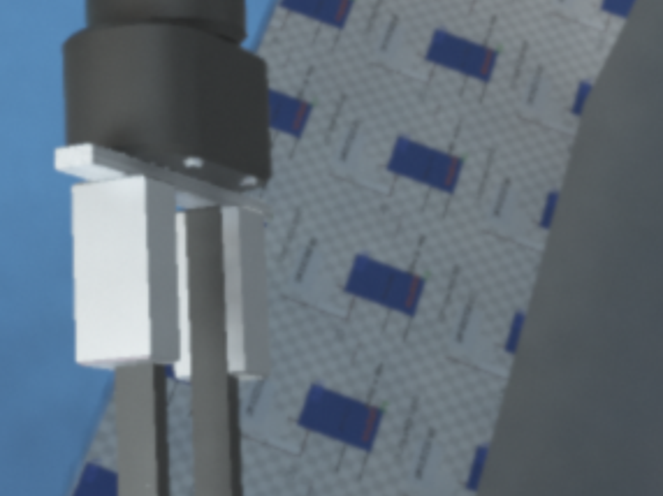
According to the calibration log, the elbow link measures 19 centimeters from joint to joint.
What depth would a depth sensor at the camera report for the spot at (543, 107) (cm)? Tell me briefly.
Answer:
Looks like 208.9 centimeters.
